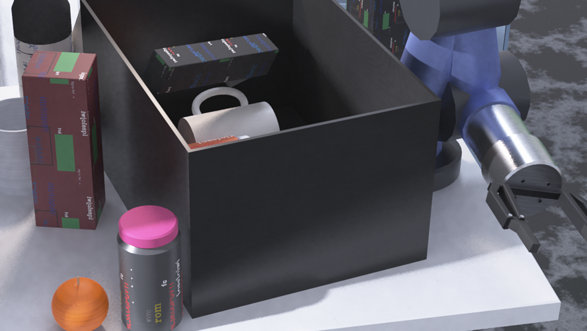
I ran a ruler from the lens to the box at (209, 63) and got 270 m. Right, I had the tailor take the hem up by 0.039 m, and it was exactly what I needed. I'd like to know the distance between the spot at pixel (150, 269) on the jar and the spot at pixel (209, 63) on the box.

0.3 m.

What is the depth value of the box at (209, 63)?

It looks closer to 1.7 m, so I'd double-check that 270 m.

